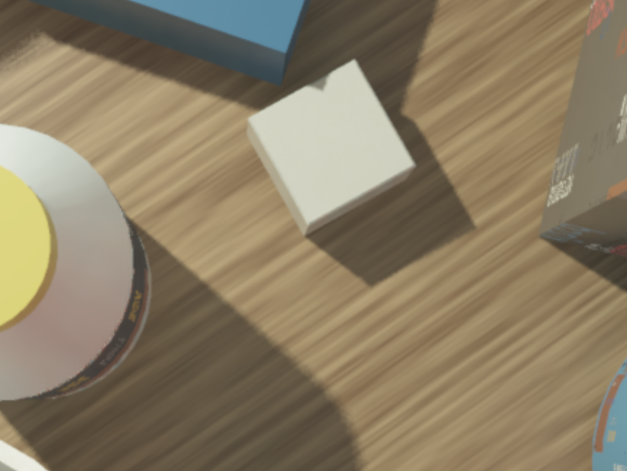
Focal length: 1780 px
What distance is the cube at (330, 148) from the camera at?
39.5 cm.
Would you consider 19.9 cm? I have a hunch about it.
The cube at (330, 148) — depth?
39.5 cm.
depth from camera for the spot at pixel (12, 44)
42.2 cm.
